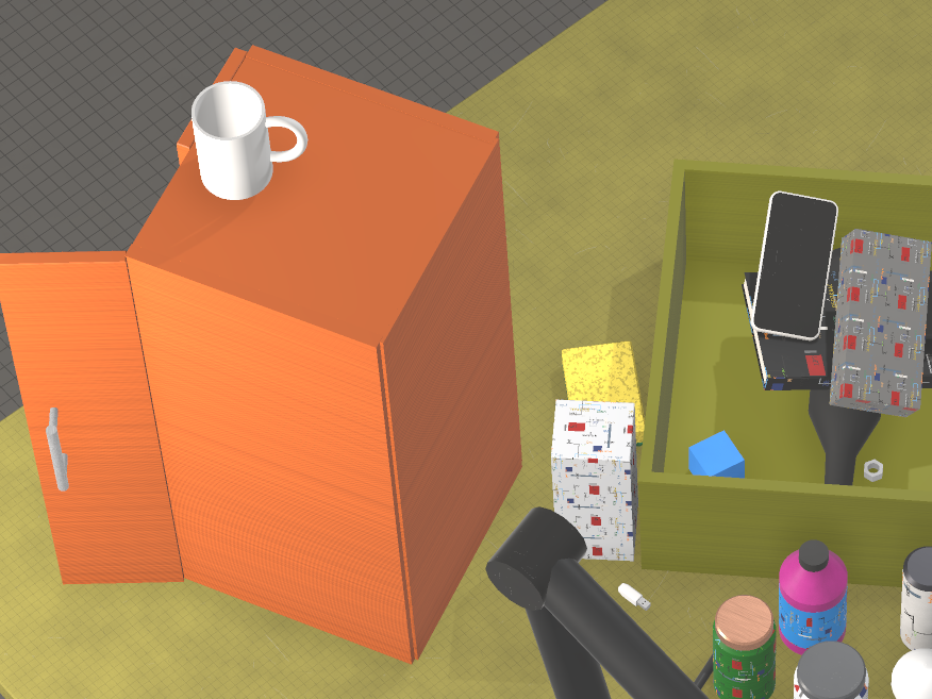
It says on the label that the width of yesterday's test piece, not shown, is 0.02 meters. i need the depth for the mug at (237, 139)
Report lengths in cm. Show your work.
Actual size ≈ 10.2 cm
Edge pixels: (196, 98), (272, 174)
Size in pixels = sqrt((272 - 196)^2 + (174 - 98)^2) = 107 px
Focal length ≈ 5090 px
Distance = focal length * actual size / size in pixels = 5090 * 10.2 / 107 = 485.2 cm
